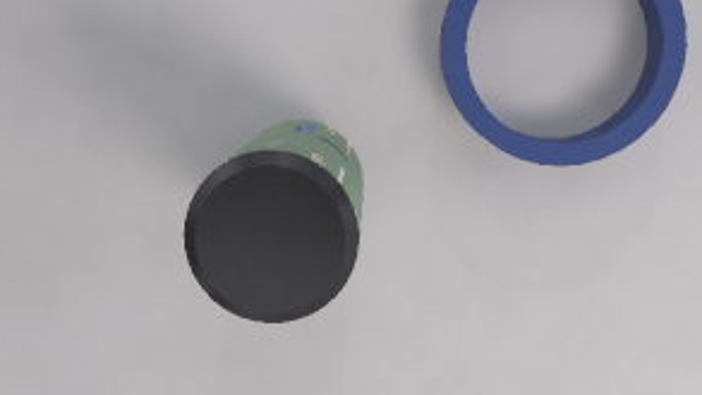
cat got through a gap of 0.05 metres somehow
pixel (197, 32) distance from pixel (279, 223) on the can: 0.153 metres
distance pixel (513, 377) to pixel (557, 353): 0.021 metres
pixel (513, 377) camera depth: 0.45 metres
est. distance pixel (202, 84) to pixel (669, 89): 0.188 metres
